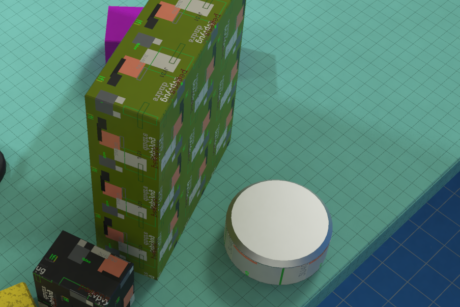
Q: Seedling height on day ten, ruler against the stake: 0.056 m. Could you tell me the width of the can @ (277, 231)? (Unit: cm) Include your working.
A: Distance from the camera ≈ 73.4 cm
Edge pixels: (226, 219), (328, 245)
Size in the image = √((328 - 226)² + (245 - 219)²) = 105 px
Focal length ≈ 930 px
True size = distance from the camera × size in the image / focal length = 73.4 × 105 / 930 = 8.3 cm
